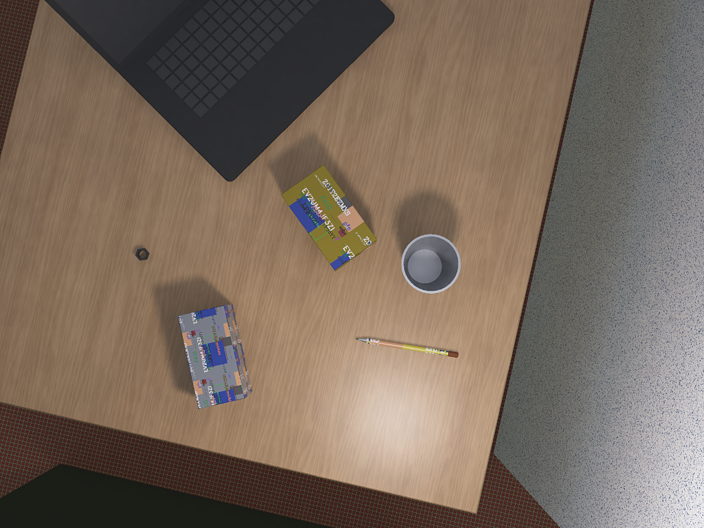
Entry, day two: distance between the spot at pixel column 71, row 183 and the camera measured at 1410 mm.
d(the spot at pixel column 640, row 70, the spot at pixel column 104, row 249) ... 1115 mm
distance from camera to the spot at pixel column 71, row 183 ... 1410 mm
